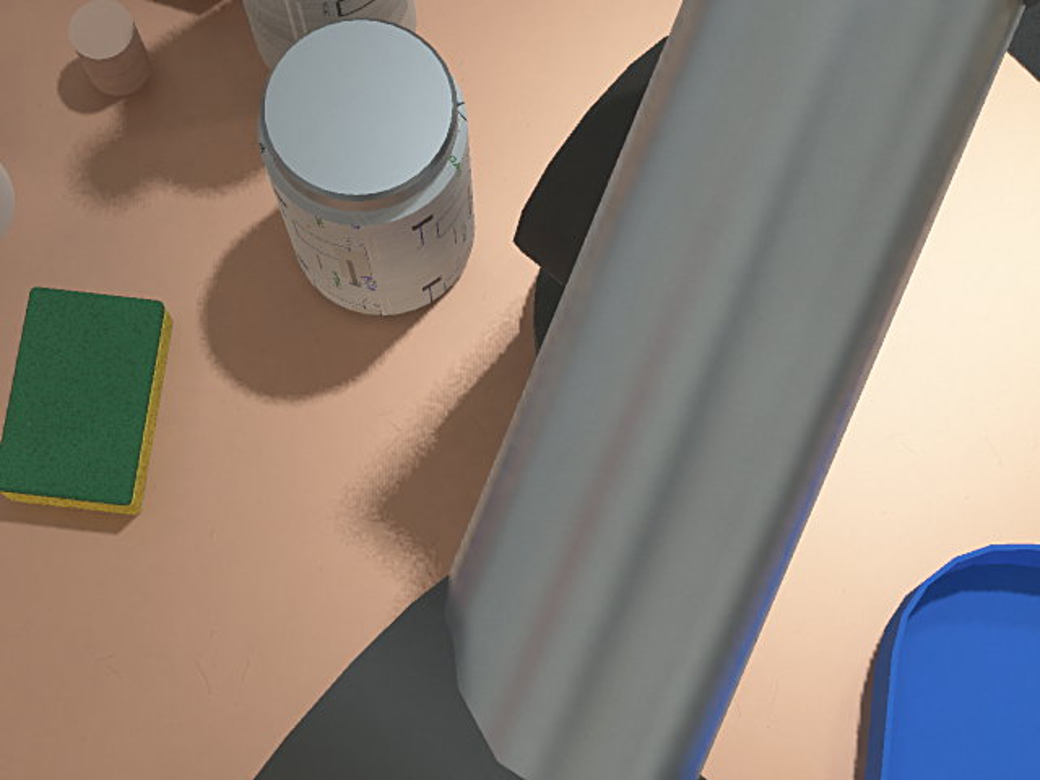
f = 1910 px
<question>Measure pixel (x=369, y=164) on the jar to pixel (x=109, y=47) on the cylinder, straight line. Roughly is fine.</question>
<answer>approximately 19 cm</answer>
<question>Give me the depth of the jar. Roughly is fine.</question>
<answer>approximately 72 cm</answer>
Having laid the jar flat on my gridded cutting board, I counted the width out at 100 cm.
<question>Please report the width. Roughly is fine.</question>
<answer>It looks closer to 8 cm, so I'd double-check that 100 cm.</answer>
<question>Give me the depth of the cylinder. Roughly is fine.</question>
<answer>approximately 85 cm</answer>
